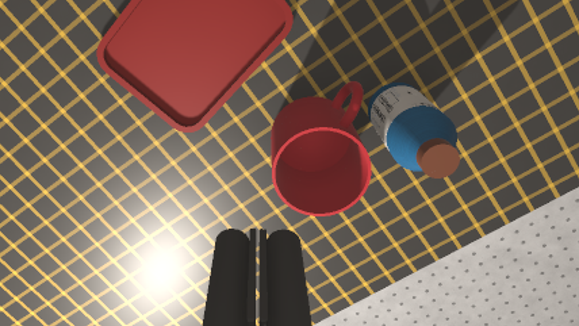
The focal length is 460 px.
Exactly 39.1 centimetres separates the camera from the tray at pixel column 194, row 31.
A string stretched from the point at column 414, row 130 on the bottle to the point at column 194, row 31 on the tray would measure 20.2 centimetres.
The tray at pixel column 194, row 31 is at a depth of 39.1 centimetres.
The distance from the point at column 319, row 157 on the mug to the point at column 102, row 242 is 25 centimetres.
